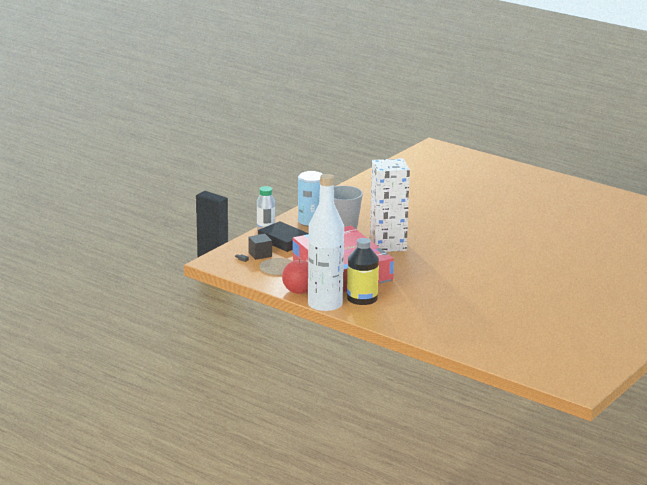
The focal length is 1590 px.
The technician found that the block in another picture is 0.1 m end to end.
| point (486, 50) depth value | 7.62 m |
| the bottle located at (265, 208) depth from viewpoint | 3.79 m |
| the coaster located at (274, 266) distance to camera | 3.64 m |
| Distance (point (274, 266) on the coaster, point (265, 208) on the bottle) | 0.2 m |
